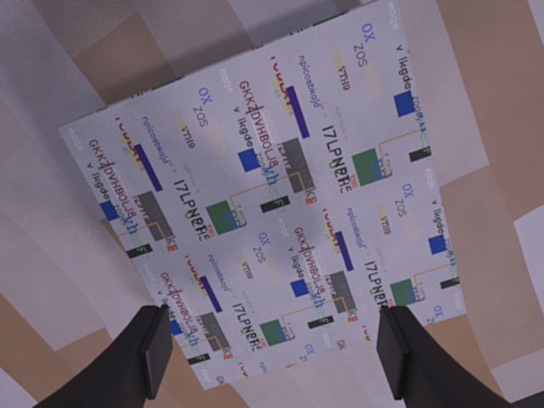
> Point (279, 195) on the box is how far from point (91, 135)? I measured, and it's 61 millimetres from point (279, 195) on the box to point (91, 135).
61 millimetres
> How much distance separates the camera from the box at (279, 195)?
about 122 millimetres
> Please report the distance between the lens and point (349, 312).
about 138 millimetres
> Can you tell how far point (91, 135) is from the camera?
about 115 millimetres
